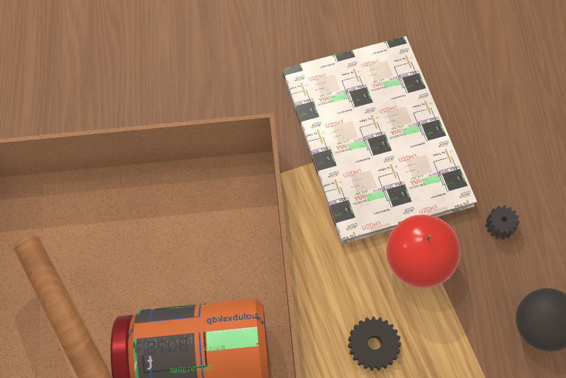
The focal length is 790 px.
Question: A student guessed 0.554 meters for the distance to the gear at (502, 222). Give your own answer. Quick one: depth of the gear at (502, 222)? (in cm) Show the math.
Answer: Actual size ~ 2.9 cm
Endpoints: (489, 214), (515, 231)
Apparent size = sqrt((515 - 489)**2 + (231 - 214)**2) = 31 px
Distance from the camera = focal length * actual size / apparent size = 790 * 2.9 / 31 = 73.9 cm
